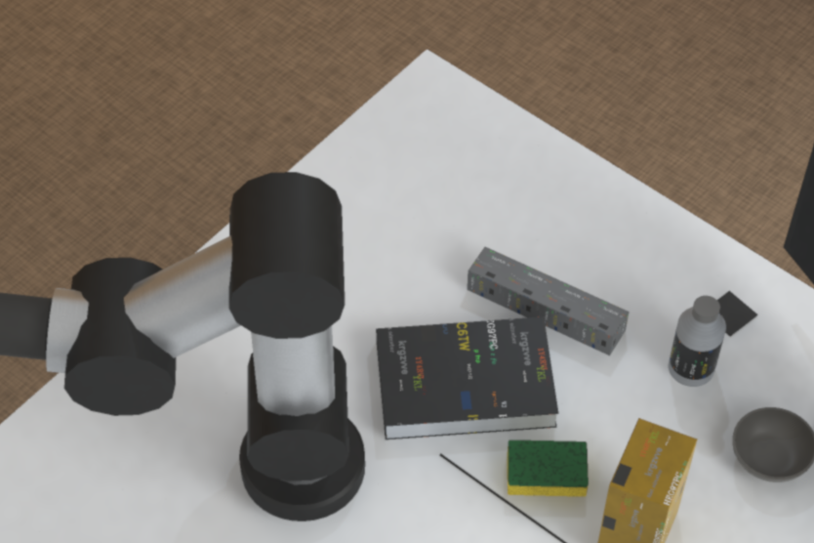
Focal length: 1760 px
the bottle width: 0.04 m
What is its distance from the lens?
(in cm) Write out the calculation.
True size ≈ 4.0 cm (as stated)
Edges: (674, 335), (721, 346)
Size in the image = √((721 - 674)² + (346 - 335)²) = 48 px
Distance = focal length × true size / size in the image = 1760 × 4.0 / 48 = 146.7 cm
